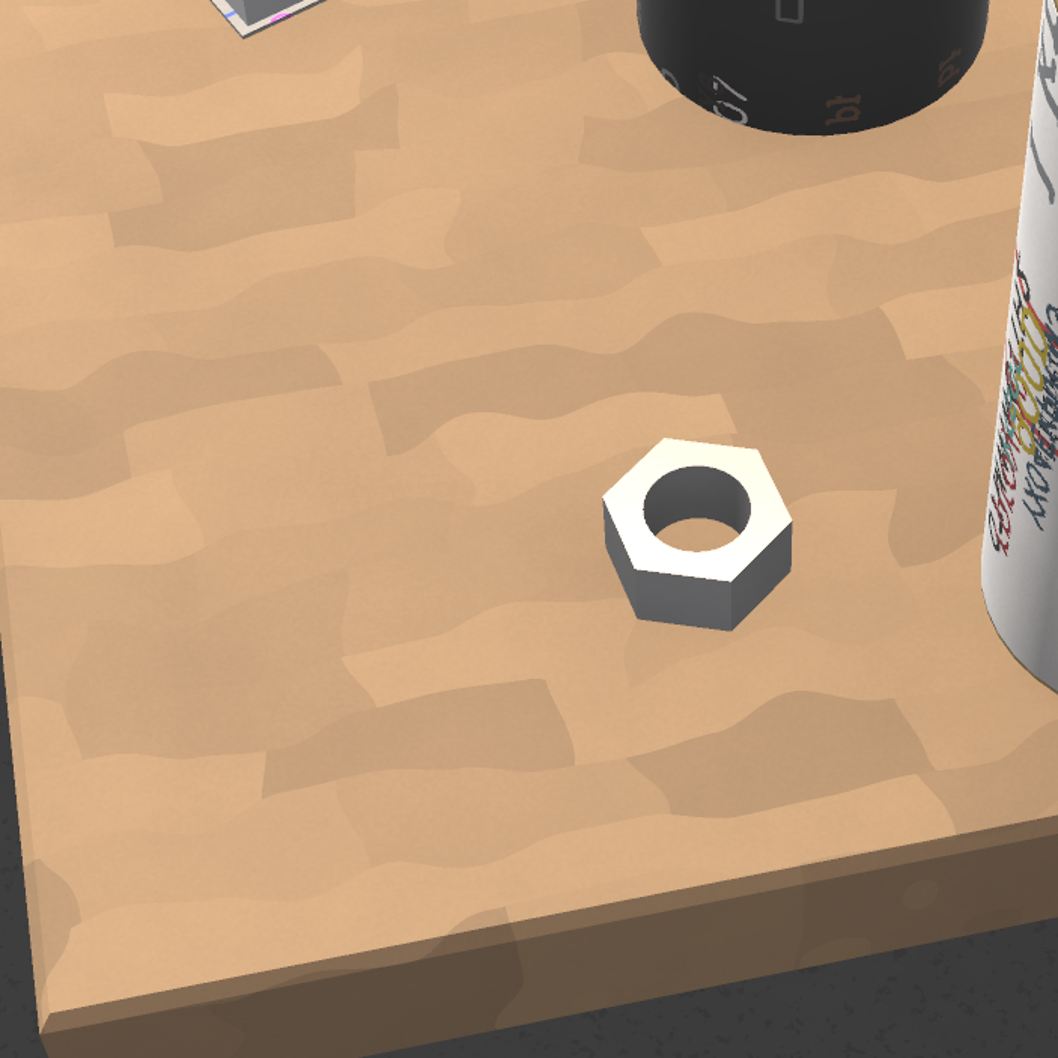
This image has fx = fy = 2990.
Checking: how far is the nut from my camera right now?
47 cm
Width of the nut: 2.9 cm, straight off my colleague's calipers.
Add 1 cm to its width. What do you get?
3.9 cm
